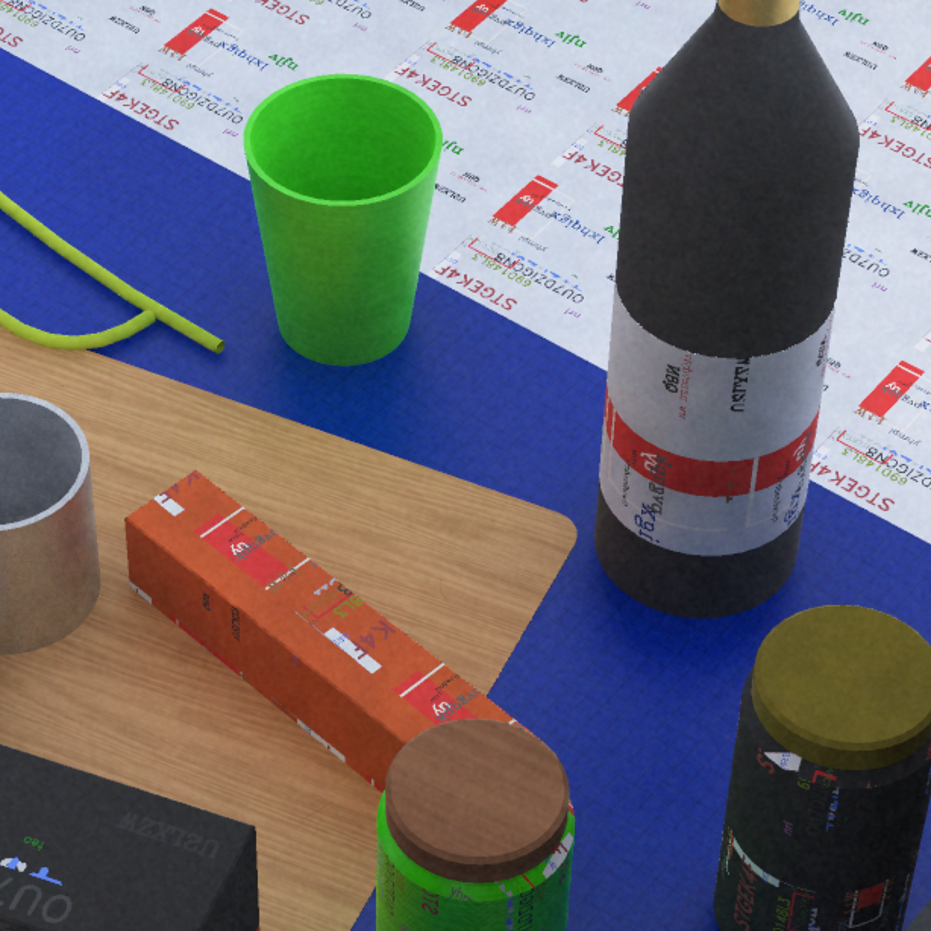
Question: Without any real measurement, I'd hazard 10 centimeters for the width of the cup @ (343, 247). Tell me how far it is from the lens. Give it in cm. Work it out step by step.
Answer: Real span: about 7.6 cm
Endpoints: (256, 203), (424, 234)
Span in the image = sqrt((424 - 256)^2 + (234 - 203)^2) = 171 px
Focal length: about 3250 px
Distance = focal length * real span / span in the image = 3250 * 7.6 / 171 = 144.4 cm
